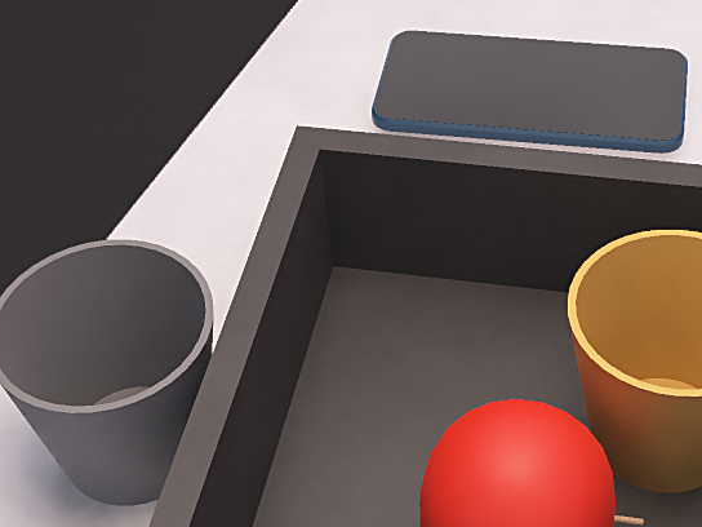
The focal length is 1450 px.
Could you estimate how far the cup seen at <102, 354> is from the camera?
60 centimetres
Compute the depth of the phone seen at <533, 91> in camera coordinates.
72 centimetres
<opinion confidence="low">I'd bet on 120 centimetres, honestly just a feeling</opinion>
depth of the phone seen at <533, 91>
72 centimetres
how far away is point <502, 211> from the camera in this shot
61 centimetres
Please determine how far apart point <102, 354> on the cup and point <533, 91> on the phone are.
26 centimetres
